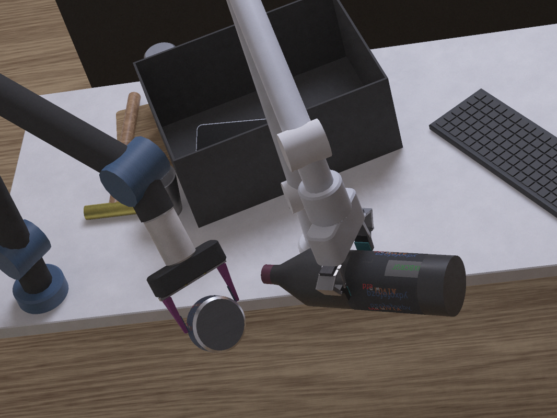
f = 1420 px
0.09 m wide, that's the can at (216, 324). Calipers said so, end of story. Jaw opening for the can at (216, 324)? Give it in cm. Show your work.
Real size ~ 9.0 cm (given)
Answer: 9.0 cm
